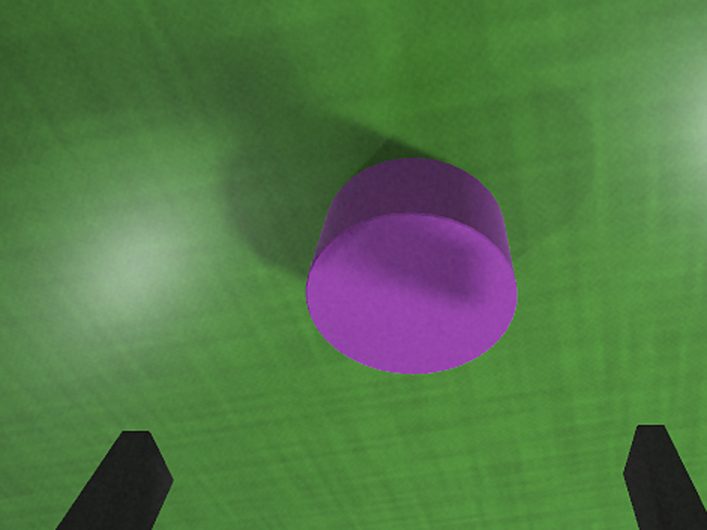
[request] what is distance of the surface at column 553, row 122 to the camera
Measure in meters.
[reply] Around 0.122 meters.
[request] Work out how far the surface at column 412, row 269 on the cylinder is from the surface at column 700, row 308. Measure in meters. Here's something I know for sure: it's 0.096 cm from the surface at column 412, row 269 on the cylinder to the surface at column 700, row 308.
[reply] Roughly 0.096 meters. The 0.096 cm figure must have the wrong number or unit.
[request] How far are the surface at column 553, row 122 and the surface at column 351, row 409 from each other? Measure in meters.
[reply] Around 0.118 meters.
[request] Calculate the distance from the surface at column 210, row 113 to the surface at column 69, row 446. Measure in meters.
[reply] Around 0.145 meters.
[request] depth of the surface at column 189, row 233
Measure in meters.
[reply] Around 0.155 meters.
